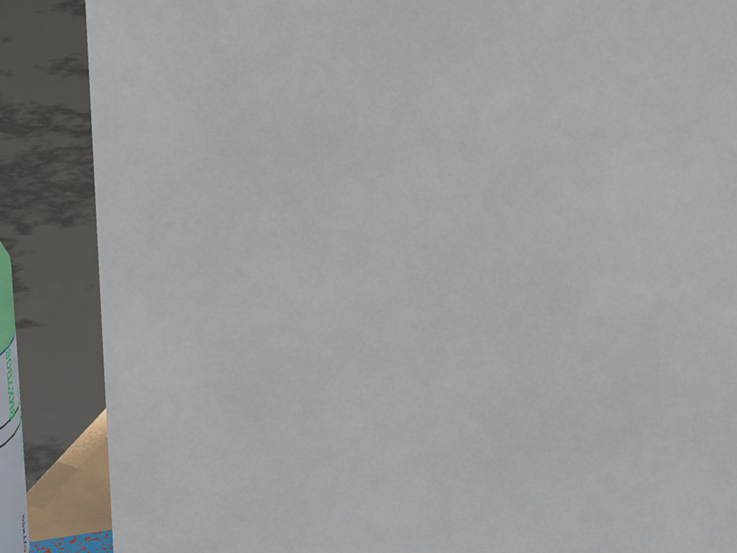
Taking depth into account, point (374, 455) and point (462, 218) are 5cm apart.
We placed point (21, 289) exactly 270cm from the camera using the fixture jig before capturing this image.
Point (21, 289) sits 270cm from the camera.
